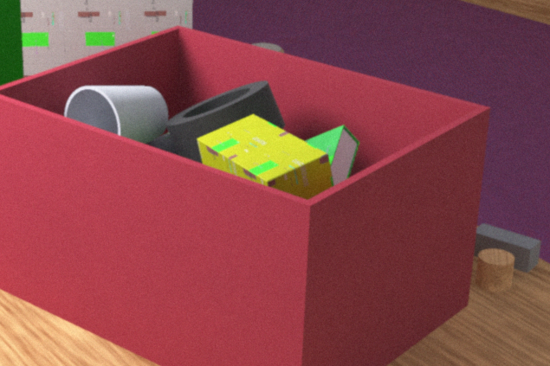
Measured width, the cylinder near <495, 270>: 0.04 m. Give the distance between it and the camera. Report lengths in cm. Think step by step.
Real size: about 4.0 cm (given)
Endpoints: (477, 268), (512, 272)
Size in the image = sqrt((512 - 477)^2 + (272 - 268)^2) = 35 px
Focal length: about 1290 px
Depth = focal length * real size / size in the image = 1290 * 4.0 / 35 = 147.4 cm
